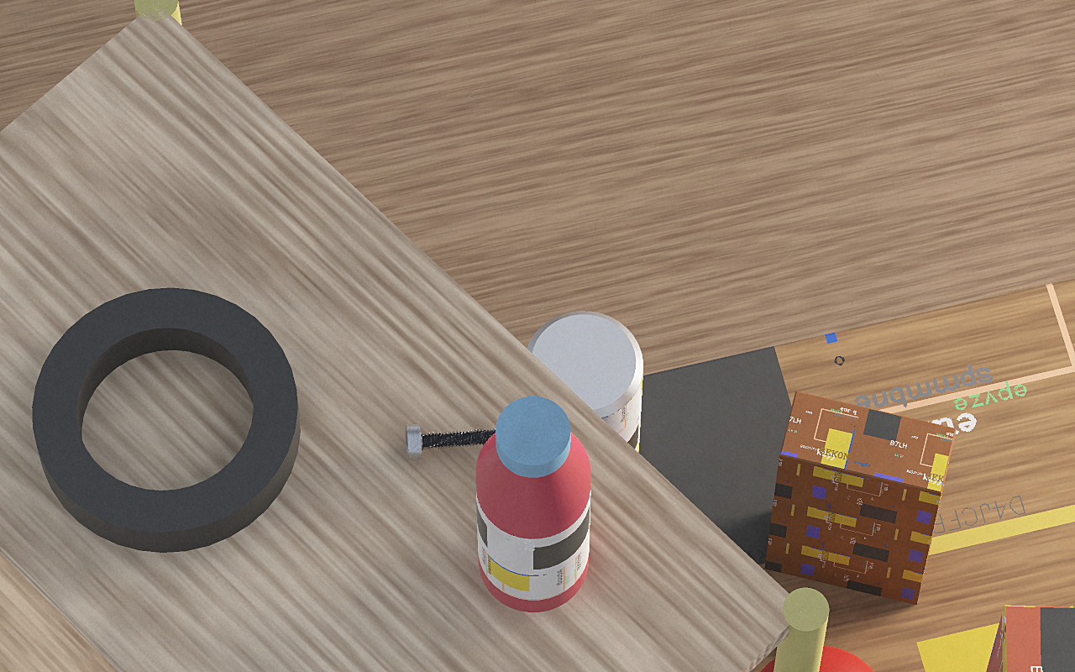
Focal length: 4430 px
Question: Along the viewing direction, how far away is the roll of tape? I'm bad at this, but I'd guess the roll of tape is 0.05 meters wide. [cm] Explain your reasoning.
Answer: Actual size: about 11.3 cm
Endpoints: (37, 450), (296, 389)
Size in pixels = sqrt((296 - 37)^2 + (450 - 389)^2) = 266 px
Distance from the camera = focal length * actual size / size in pixels = 4430 * 11.3 / 266 = 188.2 cm
